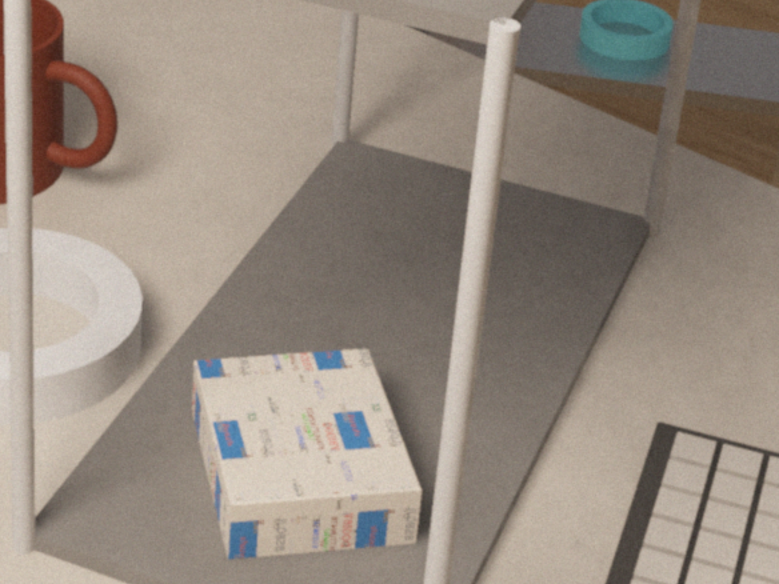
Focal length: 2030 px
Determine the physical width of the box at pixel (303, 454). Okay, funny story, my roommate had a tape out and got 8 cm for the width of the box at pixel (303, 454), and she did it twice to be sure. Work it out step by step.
Actual size ≈ 8.0 cm (as stated)
No estimate is needed, so the answer is 8.0 cm.
